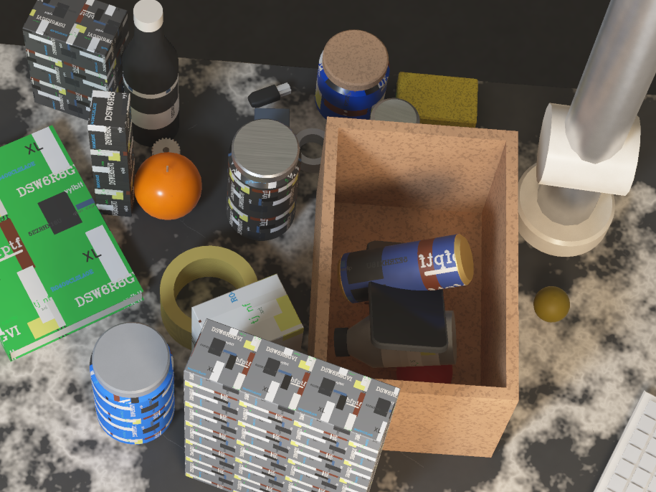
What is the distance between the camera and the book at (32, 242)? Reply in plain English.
The z-distance from the camera to the book at (32, 242) is 6 feet.
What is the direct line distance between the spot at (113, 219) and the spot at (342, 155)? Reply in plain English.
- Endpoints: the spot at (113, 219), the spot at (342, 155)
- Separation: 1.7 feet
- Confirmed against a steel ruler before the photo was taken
The direct distance between the spot at (113, 219) and the spot at (342, 155) works out to 1.7 feet.
